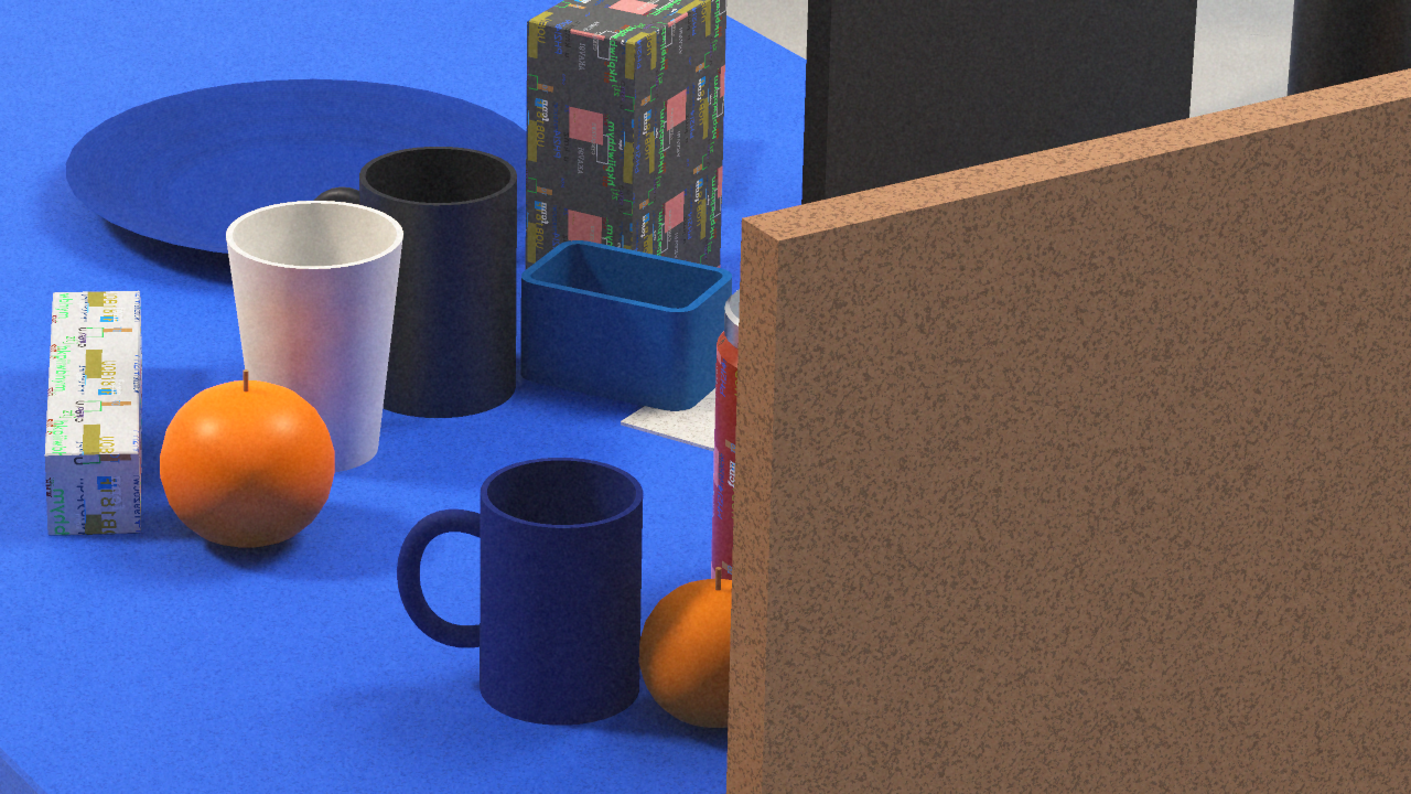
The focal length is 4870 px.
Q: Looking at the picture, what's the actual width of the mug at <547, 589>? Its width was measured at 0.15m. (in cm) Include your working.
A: Real size: about 15.0 cm, as given
Answer: 15.0 cm
